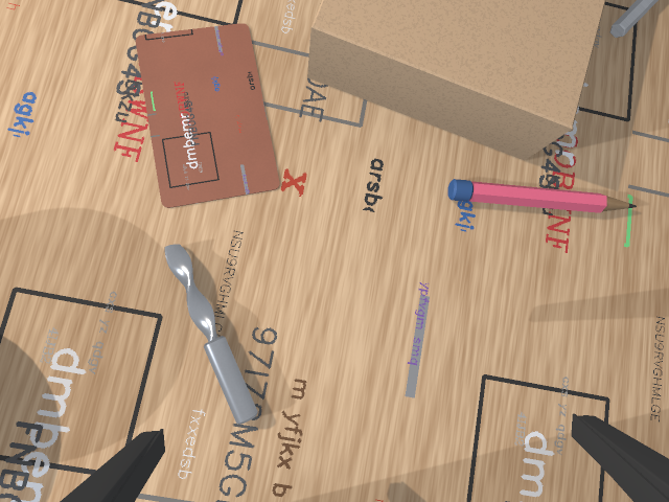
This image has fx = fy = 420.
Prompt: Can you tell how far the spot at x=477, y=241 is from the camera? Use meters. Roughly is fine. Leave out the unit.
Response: 0.21

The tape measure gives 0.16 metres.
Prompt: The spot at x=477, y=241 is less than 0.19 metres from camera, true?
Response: yes

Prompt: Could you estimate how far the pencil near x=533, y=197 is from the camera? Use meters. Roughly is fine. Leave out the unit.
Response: 0.16

